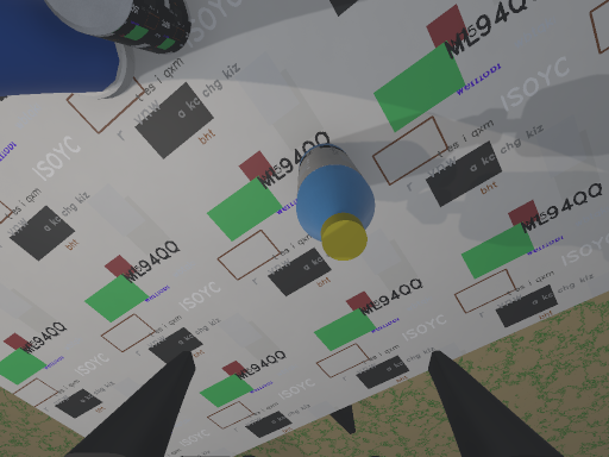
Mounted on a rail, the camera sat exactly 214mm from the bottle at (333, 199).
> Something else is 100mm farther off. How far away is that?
314mm
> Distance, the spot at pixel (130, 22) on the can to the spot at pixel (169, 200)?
About 214mm
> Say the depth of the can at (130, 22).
About 213mm
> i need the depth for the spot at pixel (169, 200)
About 387mm
